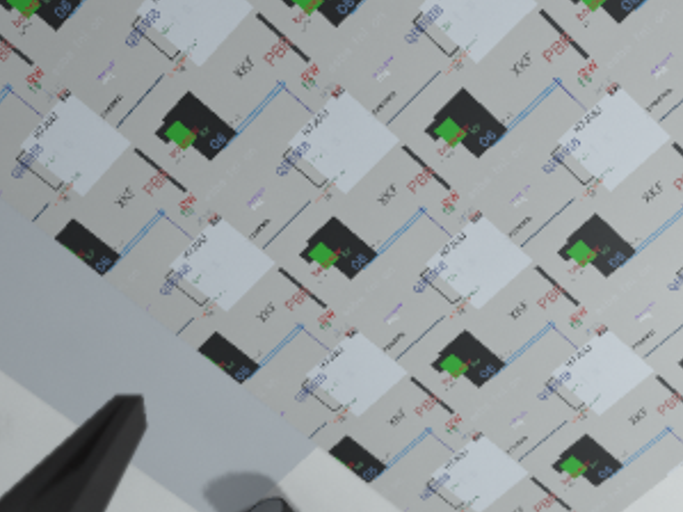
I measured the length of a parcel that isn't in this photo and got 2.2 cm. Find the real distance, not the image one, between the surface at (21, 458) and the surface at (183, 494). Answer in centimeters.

5.2 cm

